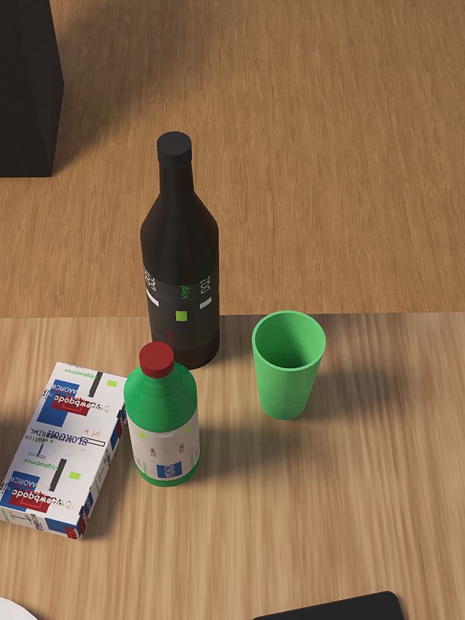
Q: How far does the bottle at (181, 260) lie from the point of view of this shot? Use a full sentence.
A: The distance from the camera to the bottle at (181, 260) is 33.4 inches.
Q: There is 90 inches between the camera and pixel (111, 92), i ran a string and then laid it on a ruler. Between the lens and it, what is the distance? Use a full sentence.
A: The distance between the lens and pixel (111, 92) is 90 inches.
